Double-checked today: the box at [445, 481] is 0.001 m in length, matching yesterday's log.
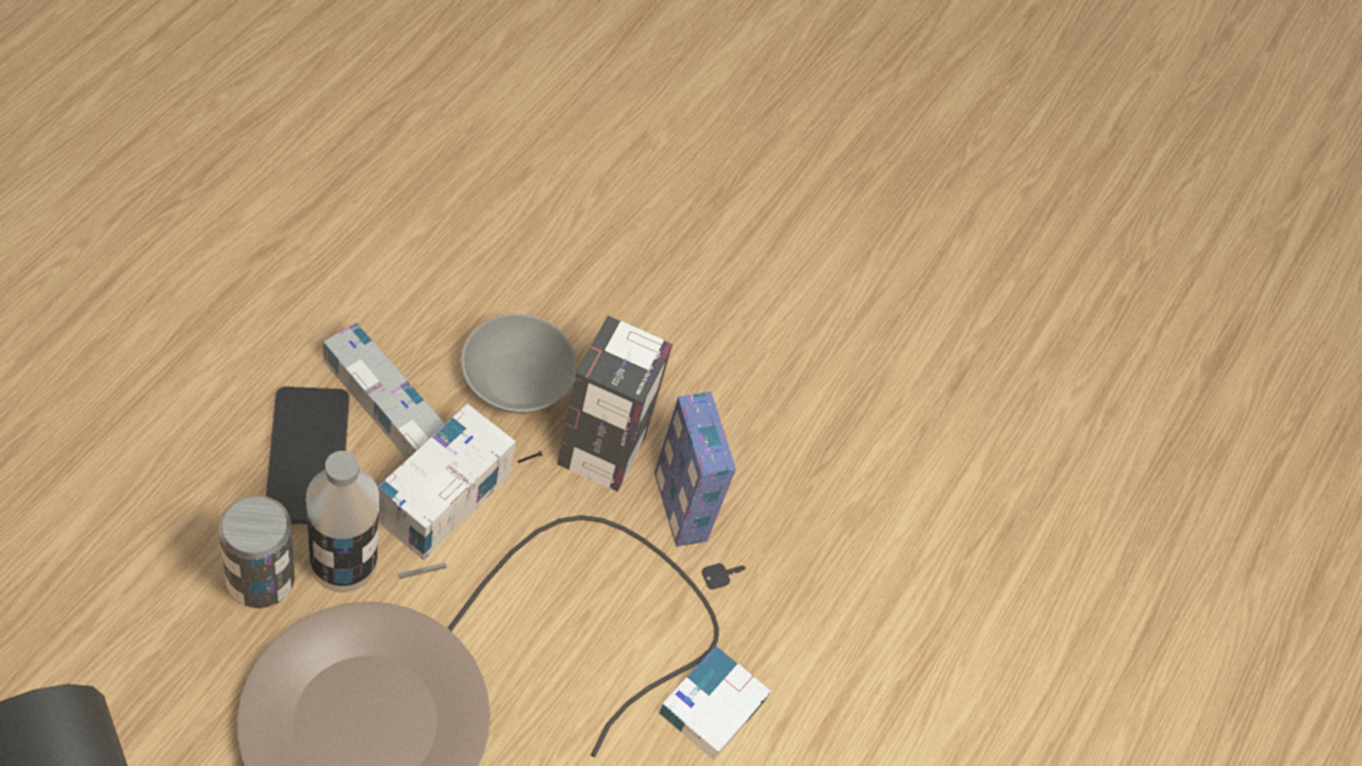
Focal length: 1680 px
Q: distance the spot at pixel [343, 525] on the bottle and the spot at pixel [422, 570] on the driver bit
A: Roughly 0.16 m
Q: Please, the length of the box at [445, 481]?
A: That 0.001 m doesn't fit this picture. I'd estimate 0.15 m.
